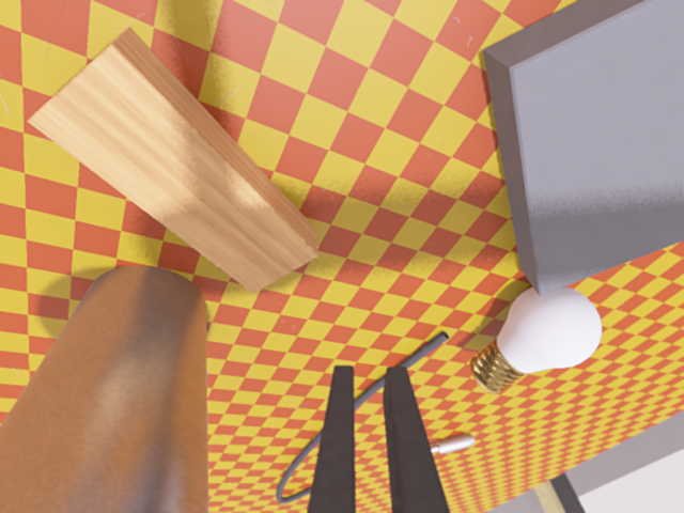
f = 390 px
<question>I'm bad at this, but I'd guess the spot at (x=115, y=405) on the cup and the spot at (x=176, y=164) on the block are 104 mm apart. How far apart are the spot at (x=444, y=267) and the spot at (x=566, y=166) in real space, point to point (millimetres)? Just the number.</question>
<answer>78</answer>
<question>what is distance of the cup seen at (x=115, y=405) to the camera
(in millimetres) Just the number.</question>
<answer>121</answer>
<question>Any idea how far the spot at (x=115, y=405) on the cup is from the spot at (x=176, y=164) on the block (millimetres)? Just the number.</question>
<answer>78</answer>
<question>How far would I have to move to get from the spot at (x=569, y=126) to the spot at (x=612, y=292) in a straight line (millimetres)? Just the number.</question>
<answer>160</answer>
